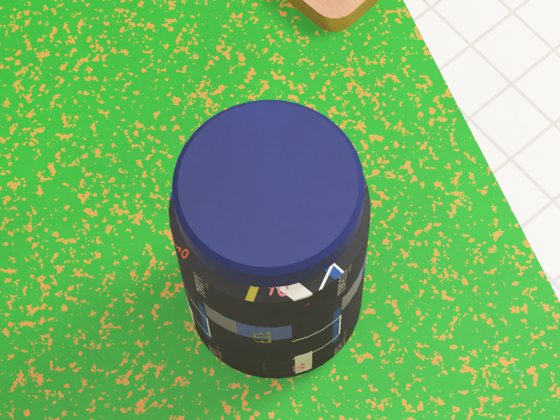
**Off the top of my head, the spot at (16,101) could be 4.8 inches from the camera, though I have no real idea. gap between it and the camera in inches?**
Close to 23.2 inches.

